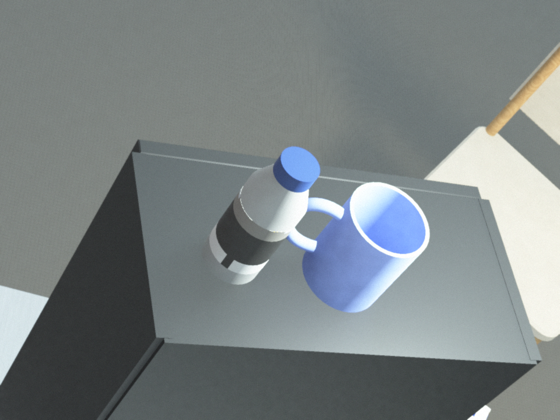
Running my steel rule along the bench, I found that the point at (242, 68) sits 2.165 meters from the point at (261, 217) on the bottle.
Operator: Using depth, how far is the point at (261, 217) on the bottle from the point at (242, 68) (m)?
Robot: 2.165 meters
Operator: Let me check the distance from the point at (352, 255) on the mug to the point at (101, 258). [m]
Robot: 0.19 meters
